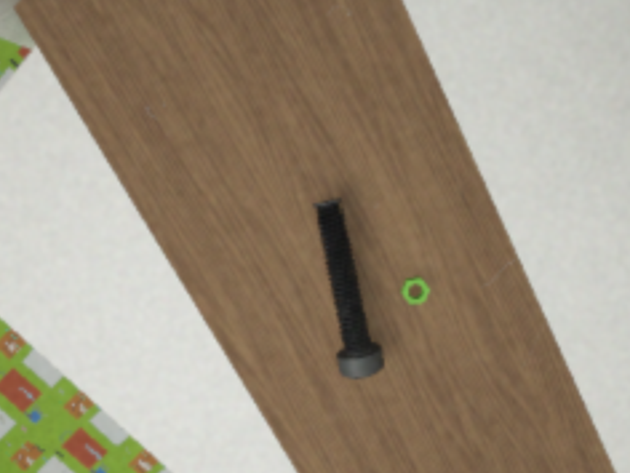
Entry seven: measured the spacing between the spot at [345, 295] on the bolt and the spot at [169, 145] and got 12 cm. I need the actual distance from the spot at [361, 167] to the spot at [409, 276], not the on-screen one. 6.4 cm
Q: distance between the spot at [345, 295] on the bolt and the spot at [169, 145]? 12 cm
